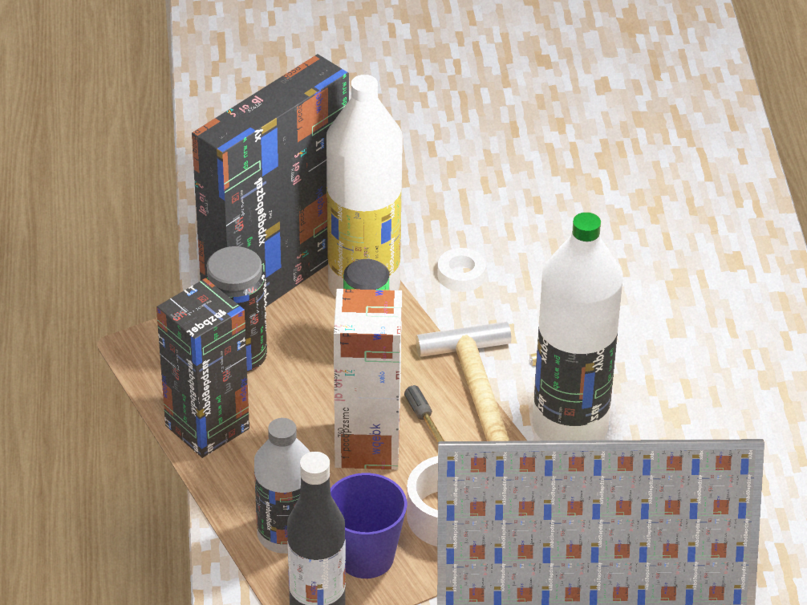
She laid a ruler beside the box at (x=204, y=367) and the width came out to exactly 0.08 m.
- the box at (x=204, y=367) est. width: 0.08 m
